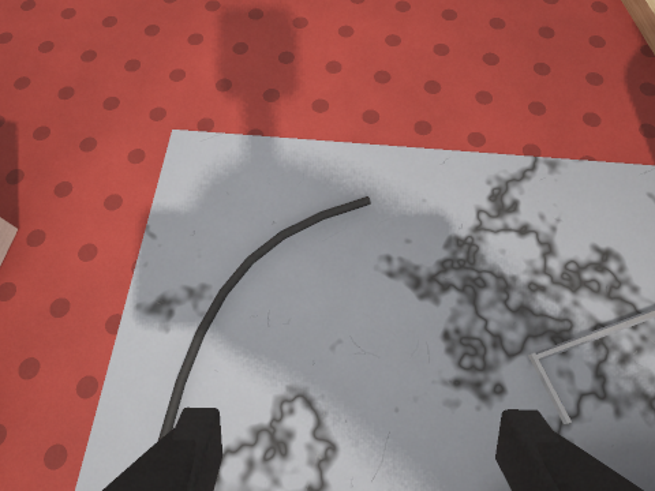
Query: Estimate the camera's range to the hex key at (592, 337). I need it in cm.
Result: Estimated at 17.7 centimetres.
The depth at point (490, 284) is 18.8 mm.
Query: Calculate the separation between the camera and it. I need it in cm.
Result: That 18.8 mm doesn't fit this picture. I'd estimate 18.8 centimetres.
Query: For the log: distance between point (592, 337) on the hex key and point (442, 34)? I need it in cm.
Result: Estimated: 16.6 centimetres.
